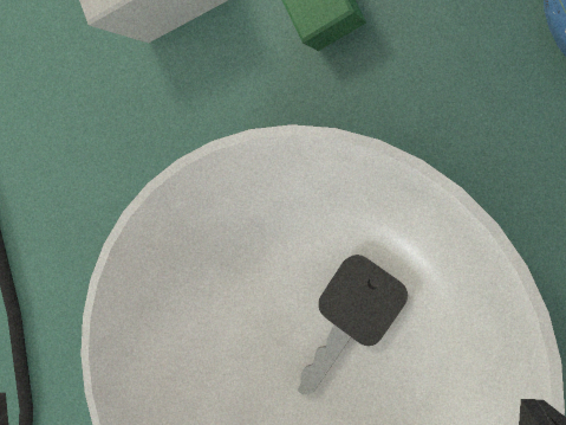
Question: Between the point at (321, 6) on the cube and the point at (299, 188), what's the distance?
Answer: 5.9 cm or so.

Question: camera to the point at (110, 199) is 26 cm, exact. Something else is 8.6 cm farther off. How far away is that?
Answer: That would be 34.6 cm.

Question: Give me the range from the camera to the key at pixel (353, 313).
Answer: Depth: 22 cm.

